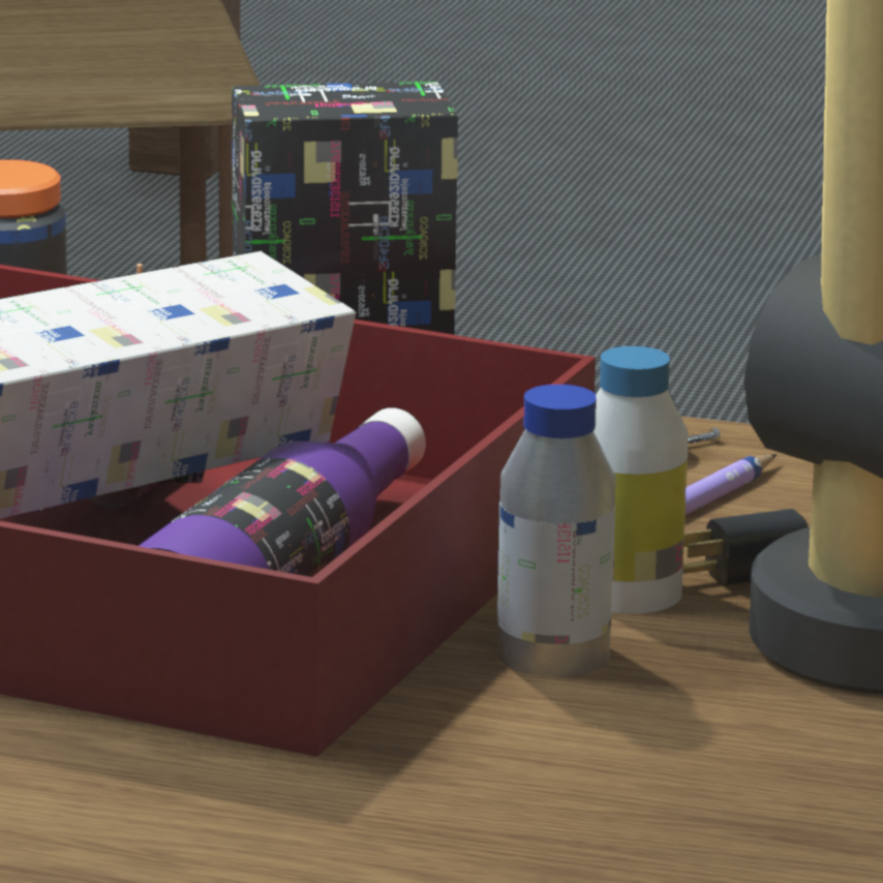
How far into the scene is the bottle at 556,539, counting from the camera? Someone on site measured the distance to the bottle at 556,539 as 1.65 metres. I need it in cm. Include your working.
Distance = 165.0 cm, as given
So the depth is 165.0 cm.
